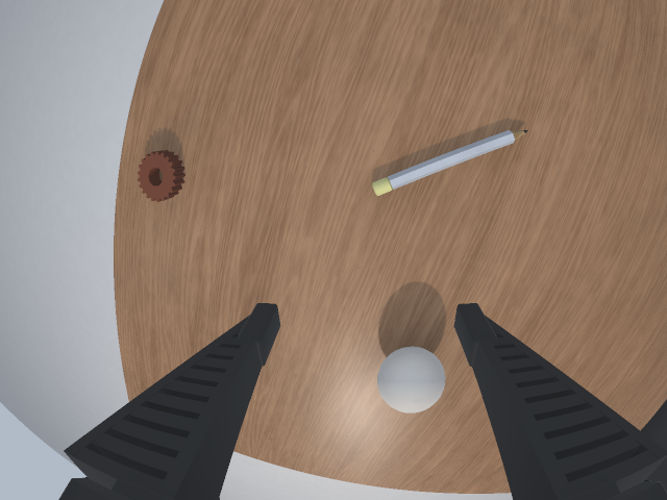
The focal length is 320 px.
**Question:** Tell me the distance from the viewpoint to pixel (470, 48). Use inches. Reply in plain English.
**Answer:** 7.1 in.

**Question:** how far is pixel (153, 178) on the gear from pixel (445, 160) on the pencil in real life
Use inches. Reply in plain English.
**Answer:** roughly 8.8 in

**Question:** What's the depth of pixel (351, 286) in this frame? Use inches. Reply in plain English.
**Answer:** Roughly 9.8 in.

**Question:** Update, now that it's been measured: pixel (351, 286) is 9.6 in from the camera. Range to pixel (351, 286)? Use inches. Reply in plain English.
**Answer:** 9.6 in from the camera.

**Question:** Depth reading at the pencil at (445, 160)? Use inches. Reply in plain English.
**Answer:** The depth is 7.7 in.

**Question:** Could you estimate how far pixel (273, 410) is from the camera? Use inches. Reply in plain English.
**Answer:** The camera is 11.9 in from pixel (273, 410).

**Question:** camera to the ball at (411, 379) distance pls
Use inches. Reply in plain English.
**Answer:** The depth is 8.3 in.

